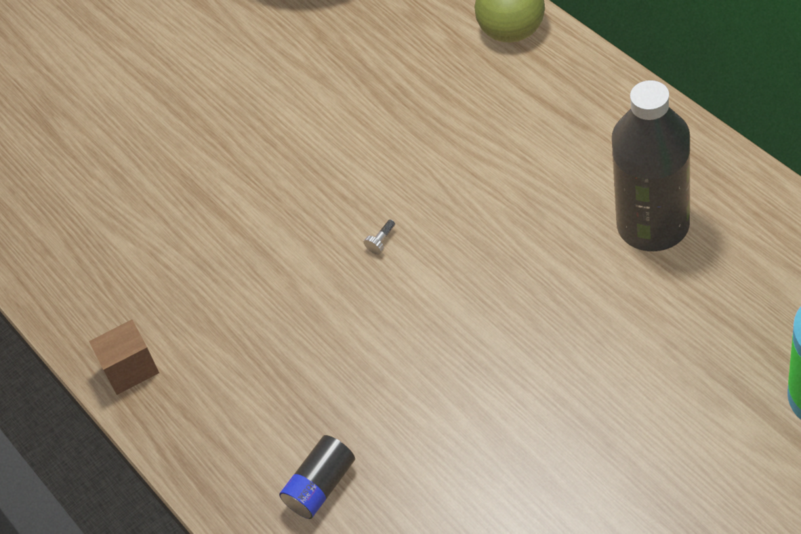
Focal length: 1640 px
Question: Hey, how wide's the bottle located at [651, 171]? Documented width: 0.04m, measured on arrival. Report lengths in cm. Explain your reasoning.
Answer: Physical span ≈ 4.0 cm (your figure)
Answer: 4.0 cm
